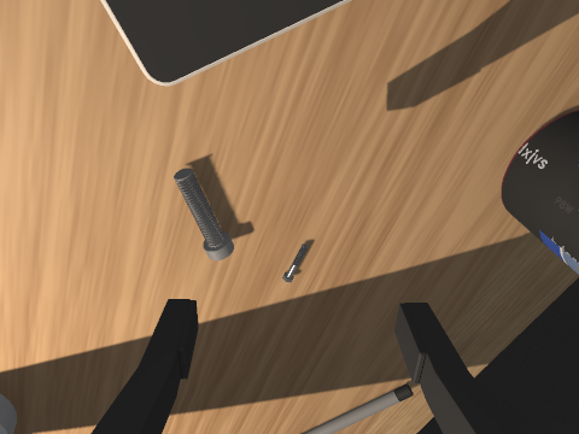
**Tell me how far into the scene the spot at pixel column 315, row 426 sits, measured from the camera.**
~38.4 cm.

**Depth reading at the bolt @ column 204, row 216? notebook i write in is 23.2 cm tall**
~21.4 cm.

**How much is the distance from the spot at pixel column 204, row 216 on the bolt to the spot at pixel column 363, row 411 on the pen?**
~25.2 cm.

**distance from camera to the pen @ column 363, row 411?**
~37.2 cm.

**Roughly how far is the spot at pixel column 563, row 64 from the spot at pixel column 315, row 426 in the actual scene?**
~32.8 cm.

